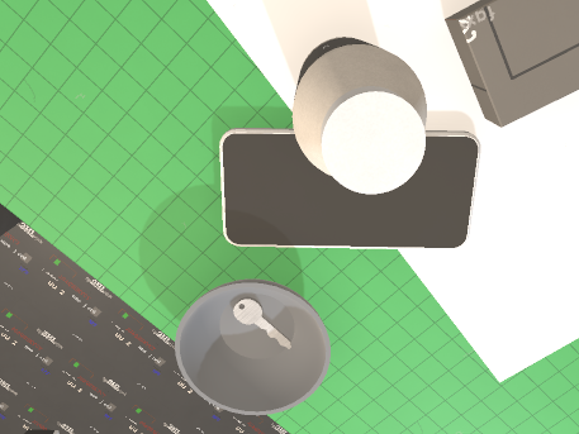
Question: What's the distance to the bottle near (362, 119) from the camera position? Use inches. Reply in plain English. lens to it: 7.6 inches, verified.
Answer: It's 7.6 inches.

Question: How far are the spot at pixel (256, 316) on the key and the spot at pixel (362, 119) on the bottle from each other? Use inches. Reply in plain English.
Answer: 10.9 inches

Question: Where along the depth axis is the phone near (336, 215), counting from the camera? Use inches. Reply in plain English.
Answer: It's 16 inches away.

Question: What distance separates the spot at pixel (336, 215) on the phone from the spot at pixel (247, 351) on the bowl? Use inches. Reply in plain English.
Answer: It comes to 5.7 inches.

